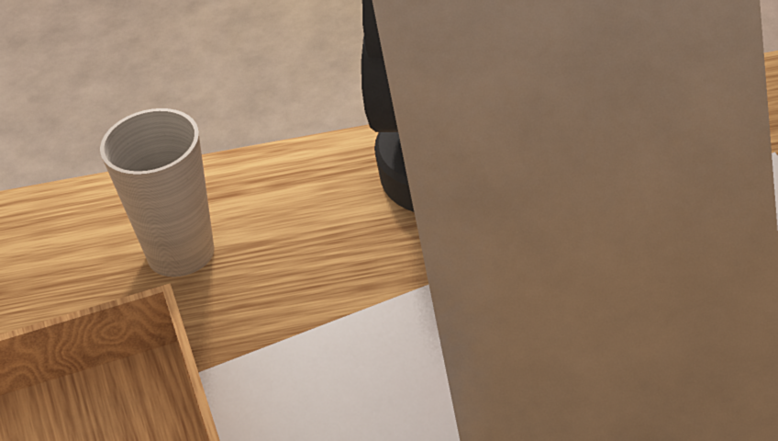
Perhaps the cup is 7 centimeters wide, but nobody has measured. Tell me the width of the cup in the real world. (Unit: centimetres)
I'd put it at 6 centimeters.

